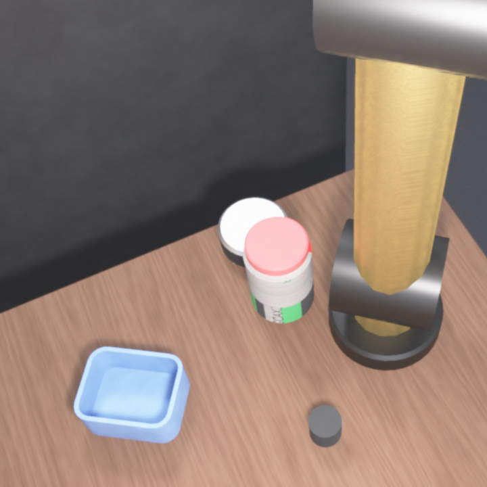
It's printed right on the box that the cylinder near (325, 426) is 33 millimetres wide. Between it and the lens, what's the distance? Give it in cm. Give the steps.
Physical size = 3.3 cm (as stated)
Edges: (308, 426), (341, 426)
Size in pixels = 341 - 308 = 33 px
Focal length ~ 770 px
Depth = focal length * physical size / size in pixels = 770 * 3.3 / 33 = 77.0 cm
